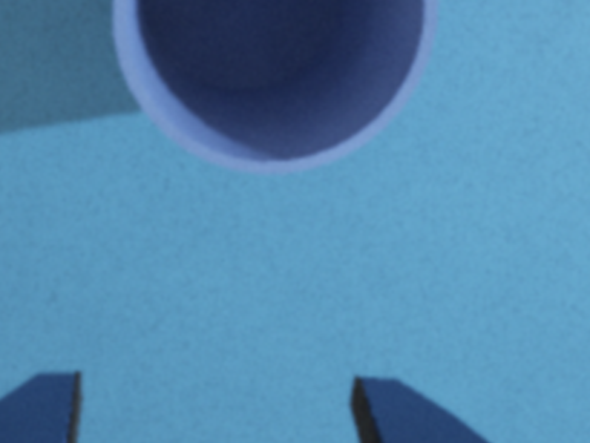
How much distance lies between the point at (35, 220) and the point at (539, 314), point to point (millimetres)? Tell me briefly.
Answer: About 195 millimetres.
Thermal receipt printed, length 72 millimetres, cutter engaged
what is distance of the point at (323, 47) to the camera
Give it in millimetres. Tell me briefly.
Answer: I'd say 277 millimetres.
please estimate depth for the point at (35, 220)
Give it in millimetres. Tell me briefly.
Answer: 290 millimetres, roughly.
